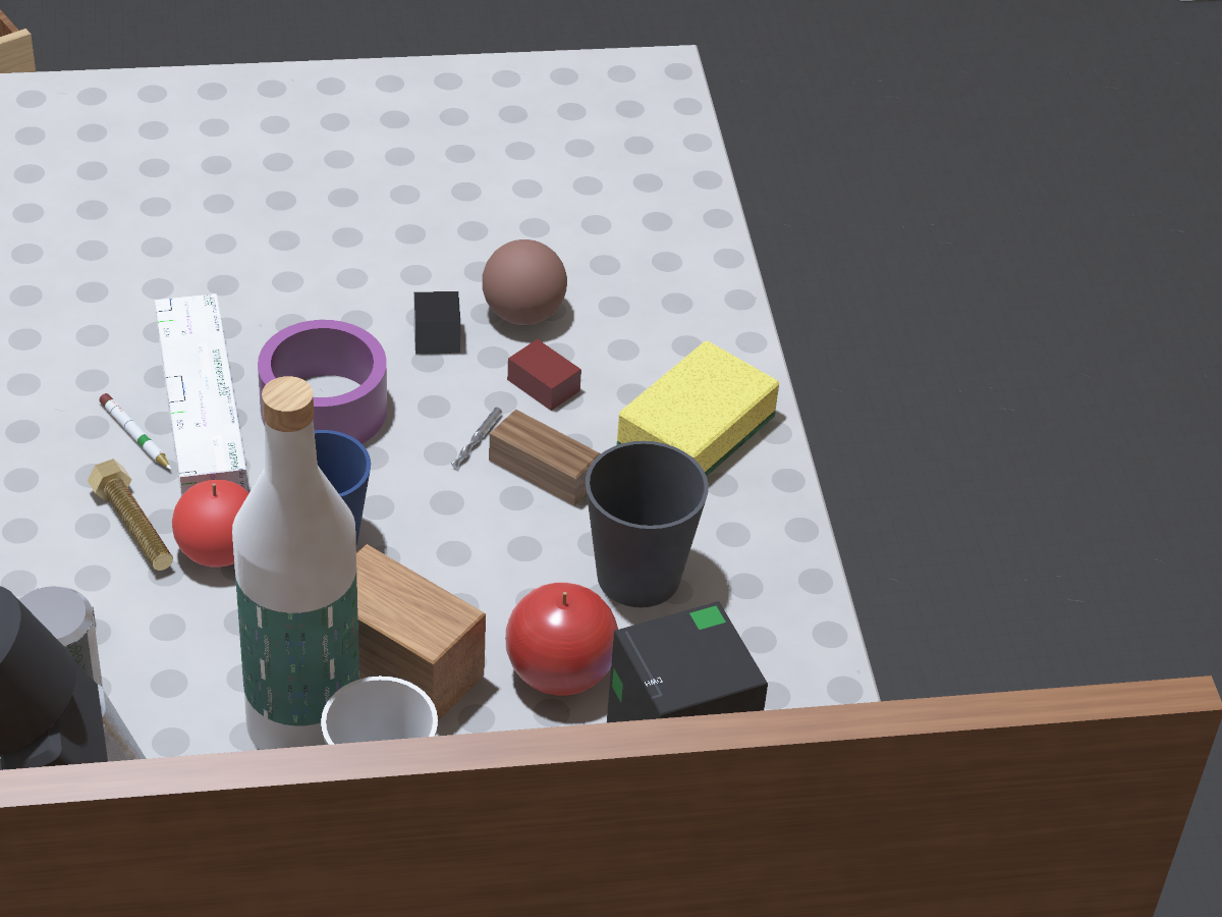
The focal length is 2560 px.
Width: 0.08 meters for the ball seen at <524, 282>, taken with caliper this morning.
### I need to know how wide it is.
No need to estimate: it's 0.08 meters.

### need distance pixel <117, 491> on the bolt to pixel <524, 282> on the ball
0.43 meters

